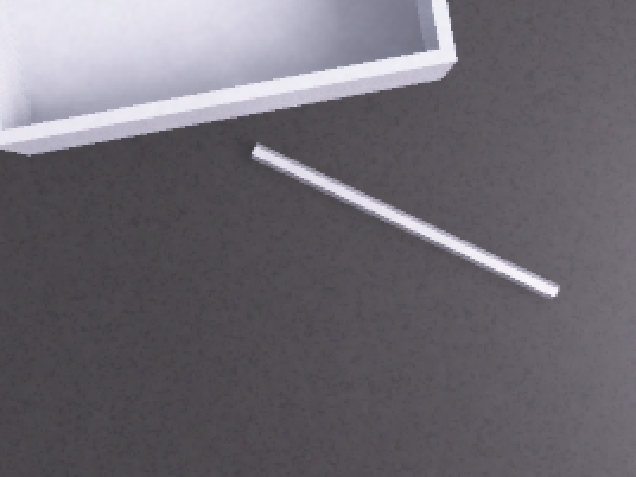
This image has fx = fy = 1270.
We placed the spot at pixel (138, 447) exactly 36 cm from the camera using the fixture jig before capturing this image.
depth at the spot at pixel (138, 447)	36 cm
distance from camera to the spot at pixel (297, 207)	35.9 cm
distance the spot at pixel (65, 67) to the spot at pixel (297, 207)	7.7 cm
